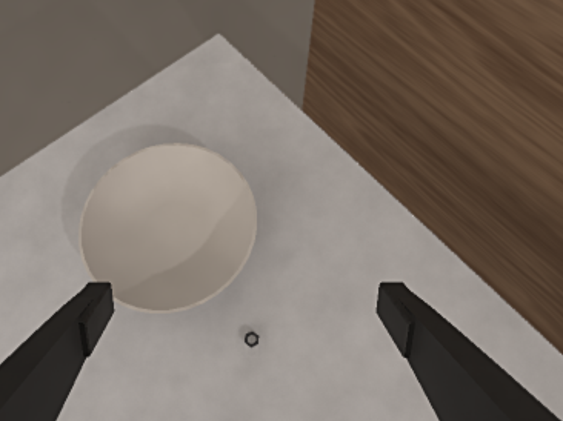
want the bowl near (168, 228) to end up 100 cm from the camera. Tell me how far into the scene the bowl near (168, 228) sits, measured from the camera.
About 41.6 cm.
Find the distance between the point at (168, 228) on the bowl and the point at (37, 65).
About 133.8 cm.
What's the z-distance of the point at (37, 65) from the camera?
About 136.1 cm.
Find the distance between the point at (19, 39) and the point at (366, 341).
About 167.4 cm.
